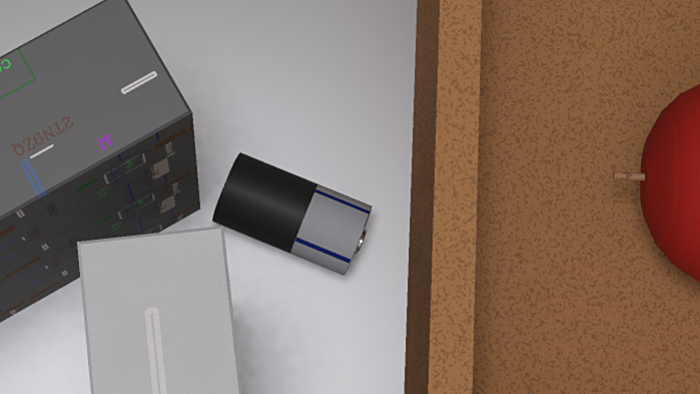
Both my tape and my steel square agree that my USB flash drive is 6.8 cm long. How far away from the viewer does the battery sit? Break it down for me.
Physical size ≈ 2.5 cm
Edge pixels: (279, 247), (307, 180)
Size in the image = √((307 - 279)² + (247 - 180)²) = 73 px
Focal length ≈ 1750 px
Distance = focal length × physical size / size in the image = 1750 × 2.5 / 73 = 59.9 cm
